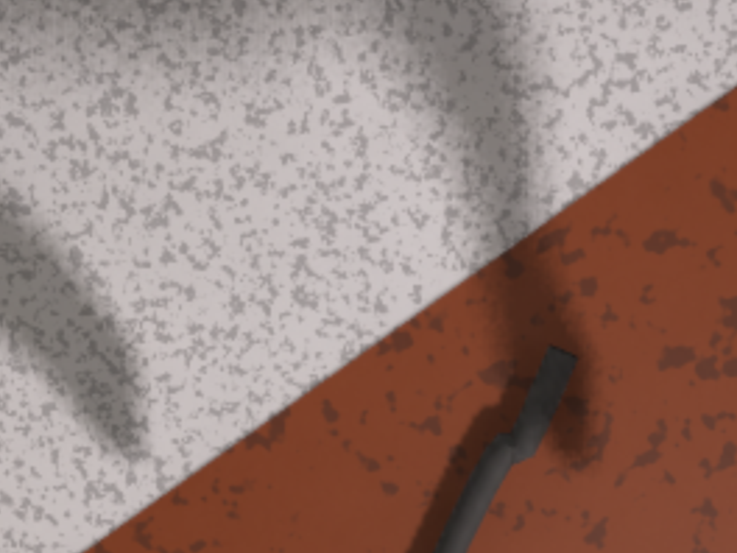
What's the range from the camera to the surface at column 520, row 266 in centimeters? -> 14.1 cm.
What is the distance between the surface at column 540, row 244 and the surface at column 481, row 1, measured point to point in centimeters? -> 4 cm.
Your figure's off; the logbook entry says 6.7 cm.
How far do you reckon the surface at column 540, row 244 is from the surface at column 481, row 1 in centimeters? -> 6.7 cm.
